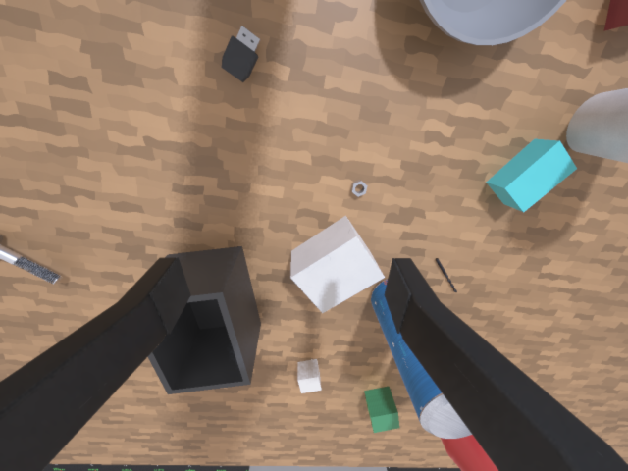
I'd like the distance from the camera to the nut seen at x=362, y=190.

23.3 centimetres.

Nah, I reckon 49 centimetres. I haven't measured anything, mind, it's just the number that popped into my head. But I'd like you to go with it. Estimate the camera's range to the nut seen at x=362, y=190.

23.3 centimetres.

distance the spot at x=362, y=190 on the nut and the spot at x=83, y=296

30.8 centimetres.

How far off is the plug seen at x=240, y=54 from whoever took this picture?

17.9 centimetres.

